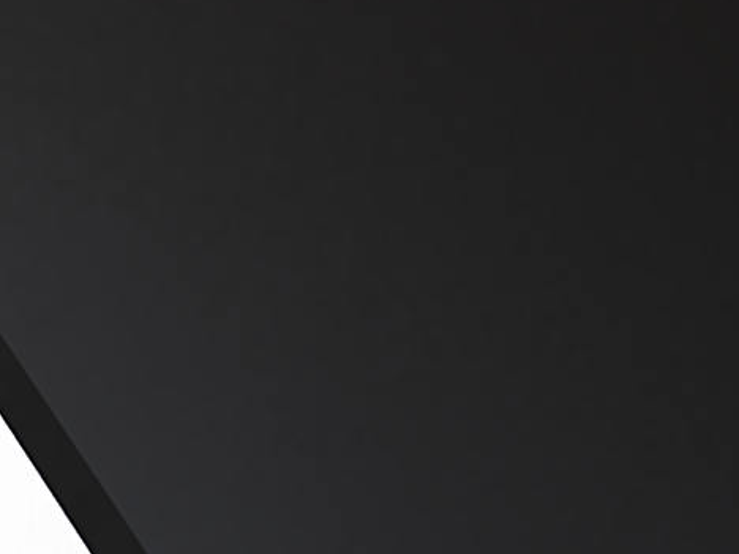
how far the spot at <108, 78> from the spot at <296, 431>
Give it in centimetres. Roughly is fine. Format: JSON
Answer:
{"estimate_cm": 4}
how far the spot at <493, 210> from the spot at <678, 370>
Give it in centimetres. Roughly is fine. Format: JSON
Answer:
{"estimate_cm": 3}
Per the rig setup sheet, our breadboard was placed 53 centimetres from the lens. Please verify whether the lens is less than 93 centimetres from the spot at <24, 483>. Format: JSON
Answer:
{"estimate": true}
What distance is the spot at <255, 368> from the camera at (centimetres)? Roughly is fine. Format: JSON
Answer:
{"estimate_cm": 44}
